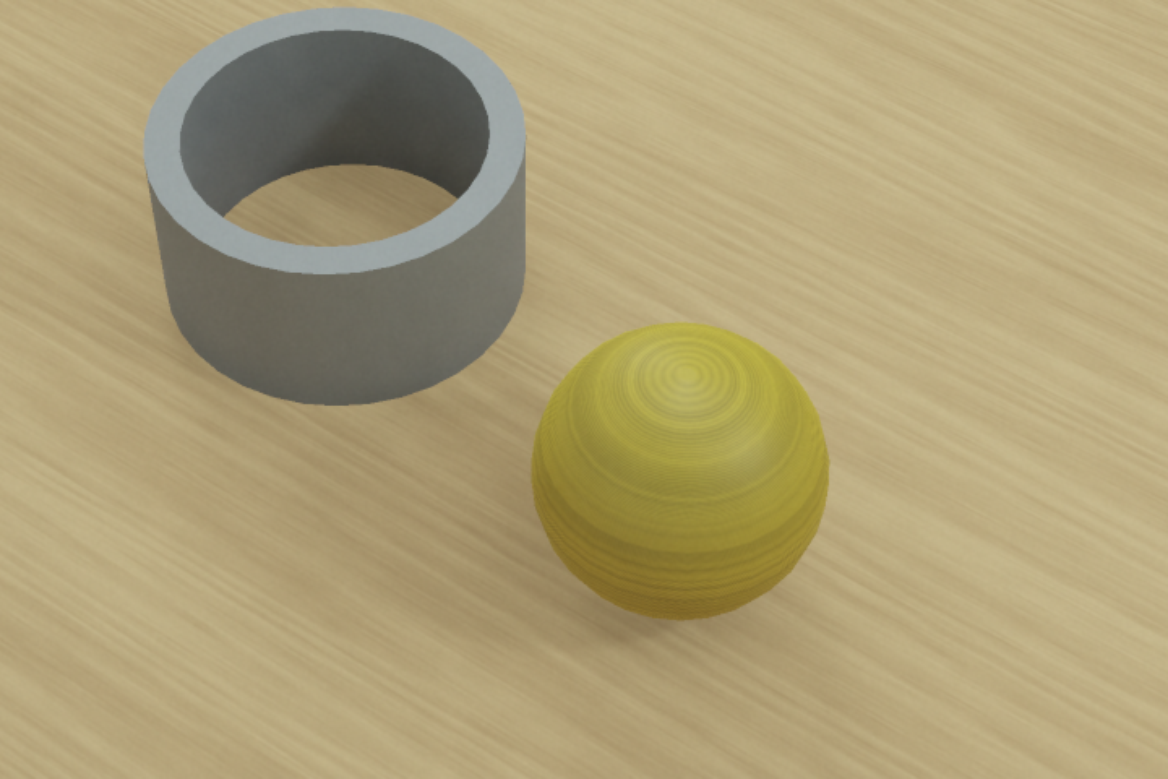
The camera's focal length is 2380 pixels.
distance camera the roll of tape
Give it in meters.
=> 0.63 m
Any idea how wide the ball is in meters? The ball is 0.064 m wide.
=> 0.064 m
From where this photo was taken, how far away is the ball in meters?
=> 0.498 m
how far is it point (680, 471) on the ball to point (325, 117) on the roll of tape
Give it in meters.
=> 0.177 m
